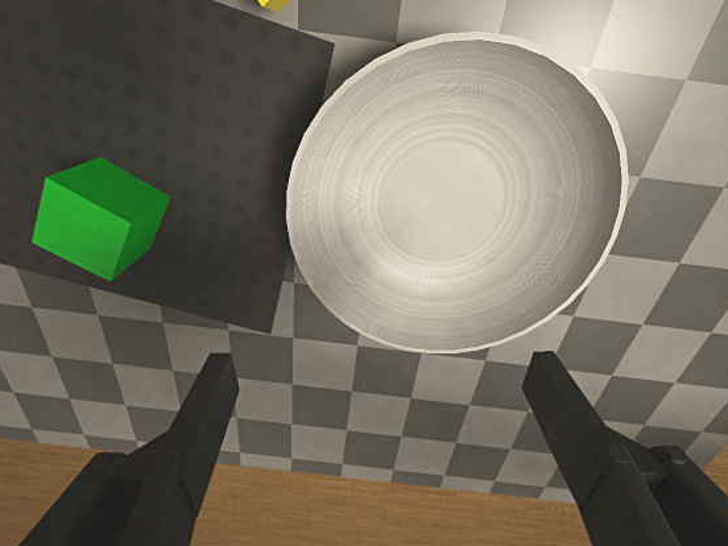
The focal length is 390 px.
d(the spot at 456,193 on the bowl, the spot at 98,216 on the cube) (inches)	8.2
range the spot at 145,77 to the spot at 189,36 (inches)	1.4
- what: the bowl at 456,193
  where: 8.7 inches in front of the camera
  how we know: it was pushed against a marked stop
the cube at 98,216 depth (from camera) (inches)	7.8
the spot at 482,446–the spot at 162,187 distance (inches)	12.4
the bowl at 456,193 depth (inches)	8.7
